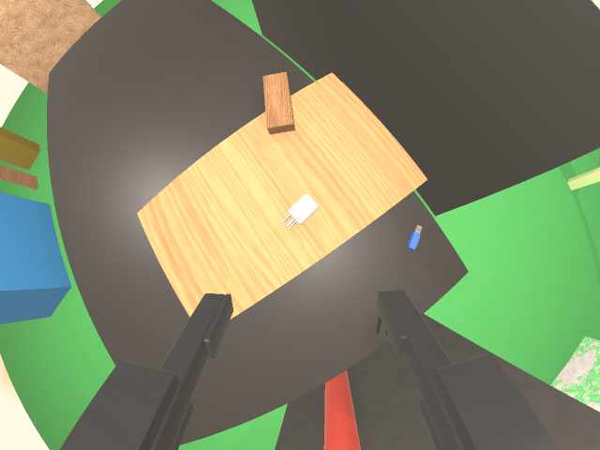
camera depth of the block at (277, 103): 37.1 cm
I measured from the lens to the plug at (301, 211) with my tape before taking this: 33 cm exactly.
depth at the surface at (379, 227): 34.3 cm
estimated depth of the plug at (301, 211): 33 cm
